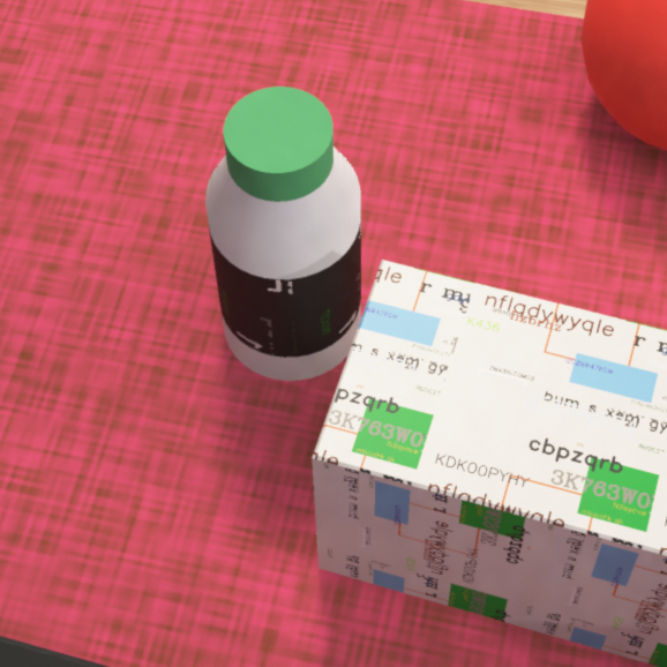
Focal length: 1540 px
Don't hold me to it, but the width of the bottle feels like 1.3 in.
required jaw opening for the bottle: 1.7 in
